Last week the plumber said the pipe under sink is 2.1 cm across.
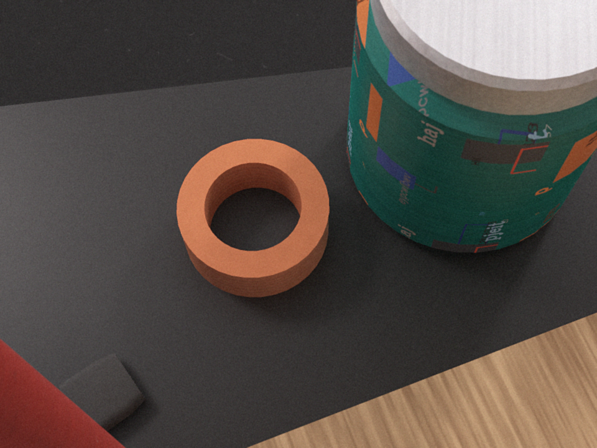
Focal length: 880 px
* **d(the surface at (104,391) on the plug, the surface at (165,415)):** 2.1 cm
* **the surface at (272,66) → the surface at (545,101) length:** 89.1 cm
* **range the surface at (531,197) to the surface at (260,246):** 9.4 cm
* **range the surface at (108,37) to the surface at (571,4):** 95.7 cm
